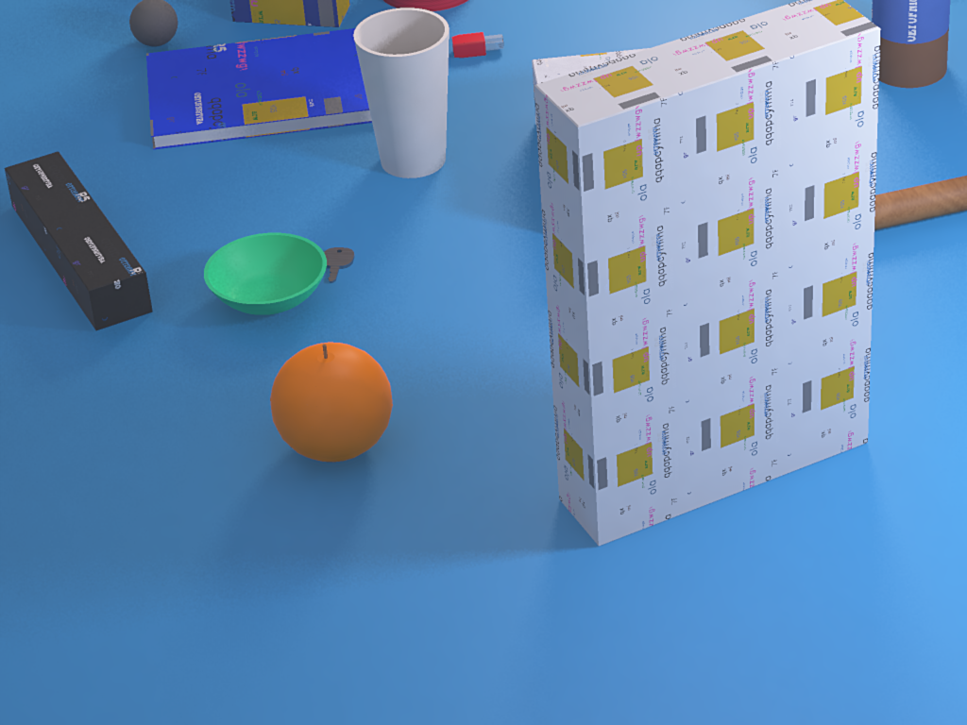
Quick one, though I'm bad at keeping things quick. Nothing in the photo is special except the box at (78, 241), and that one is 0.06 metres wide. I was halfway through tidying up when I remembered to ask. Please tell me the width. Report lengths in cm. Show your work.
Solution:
True span ≈ 6.0 cm (your figure)
So the width is 6.0 cm.
